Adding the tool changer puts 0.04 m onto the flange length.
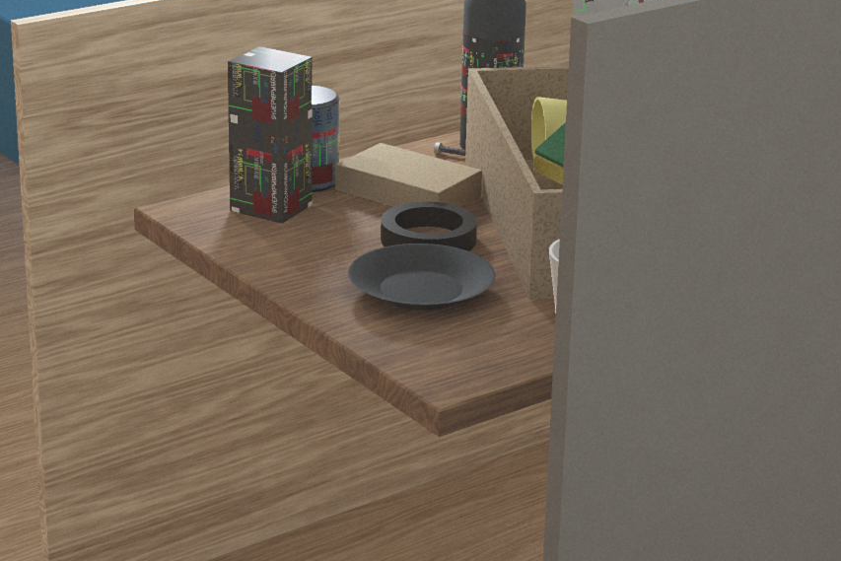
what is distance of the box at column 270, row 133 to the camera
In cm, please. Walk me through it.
Physical size ~ 19.3 cm
Edges: (270, 49), (270, 220)
Apparent size = 220 - 49 = 171 px
Focal length ~ 2010 px
Depth = focal length * physical size / apparent size = 2010 * 19.3 / 171 = 226.9 cm
